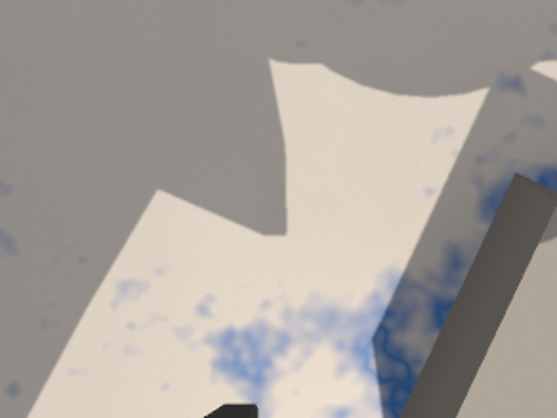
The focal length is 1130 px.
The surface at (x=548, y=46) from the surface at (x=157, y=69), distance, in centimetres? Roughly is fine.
7 centimeters.

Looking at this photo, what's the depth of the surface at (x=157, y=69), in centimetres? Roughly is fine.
19 centimeters.

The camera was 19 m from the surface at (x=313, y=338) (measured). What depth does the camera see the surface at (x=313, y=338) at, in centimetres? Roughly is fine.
It looks closer to 19 centimeters, so I'd double-check that 19 m.

